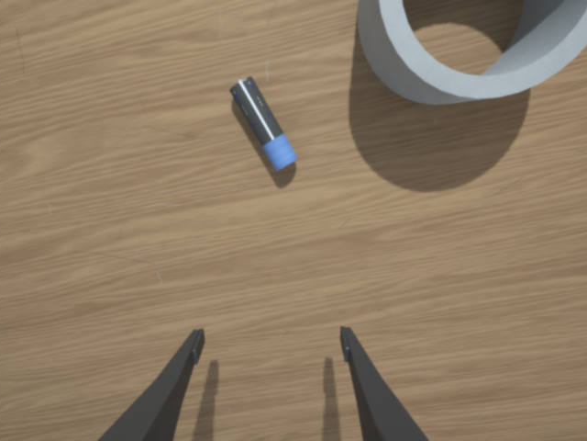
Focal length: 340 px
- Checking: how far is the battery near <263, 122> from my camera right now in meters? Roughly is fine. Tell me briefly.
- Depth: 0.18 meters.
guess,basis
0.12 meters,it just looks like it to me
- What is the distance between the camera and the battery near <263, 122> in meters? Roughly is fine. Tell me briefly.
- Estimated at 0.18 meters.
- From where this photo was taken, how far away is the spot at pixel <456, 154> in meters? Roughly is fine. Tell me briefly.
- Maybe 0.2 meters.
